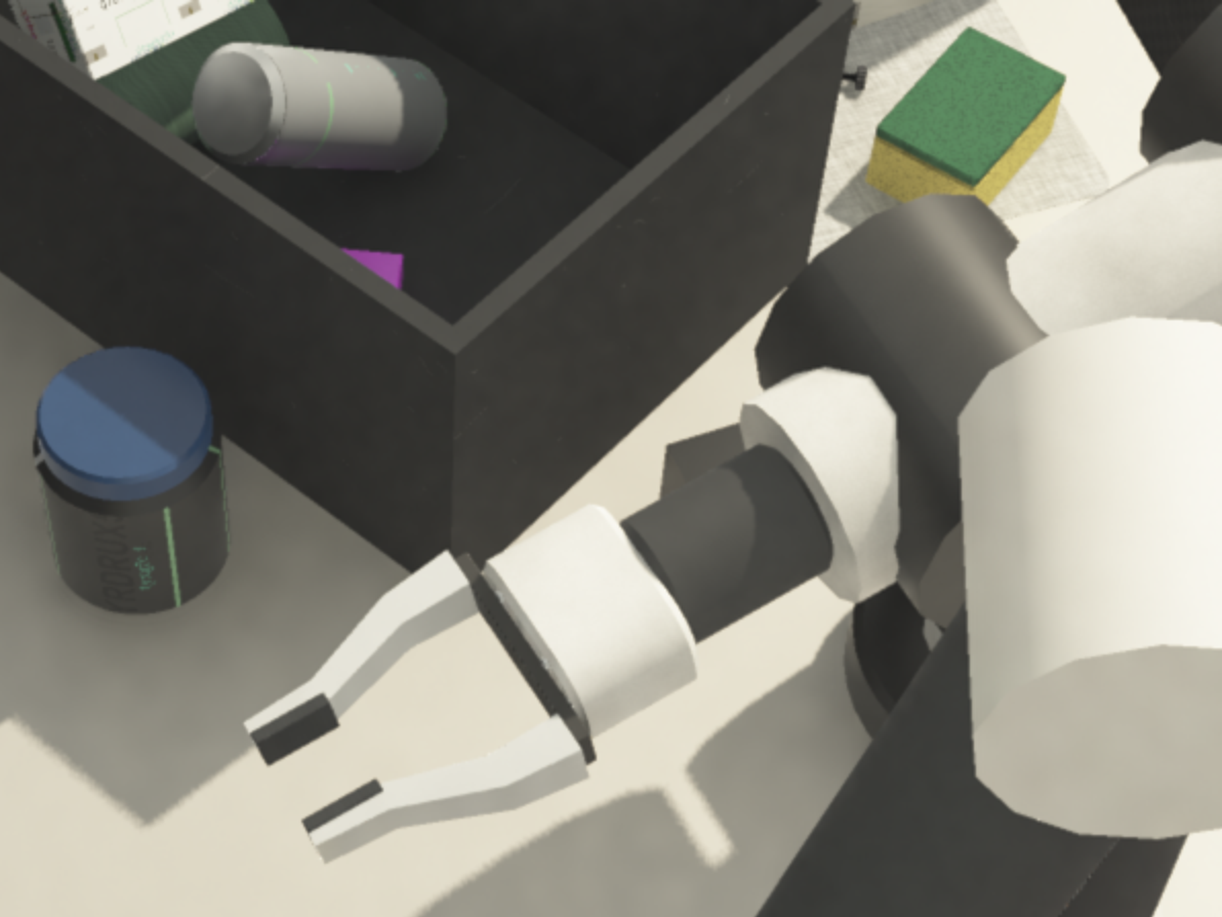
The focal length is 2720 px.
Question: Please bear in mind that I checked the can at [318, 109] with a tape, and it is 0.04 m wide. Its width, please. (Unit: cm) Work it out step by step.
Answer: Actual size ~ 4.0 cm (from the question)
There's nothing to calculate: the width is 4.0 cm.
